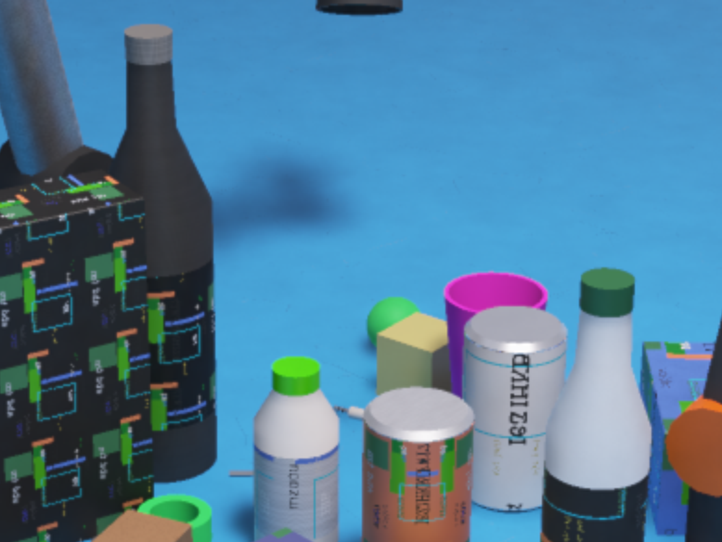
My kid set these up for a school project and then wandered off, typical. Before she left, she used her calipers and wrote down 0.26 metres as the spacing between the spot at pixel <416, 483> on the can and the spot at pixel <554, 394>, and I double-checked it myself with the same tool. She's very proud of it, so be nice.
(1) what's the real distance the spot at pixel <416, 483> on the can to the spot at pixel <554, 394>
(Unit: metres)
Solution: 0.26
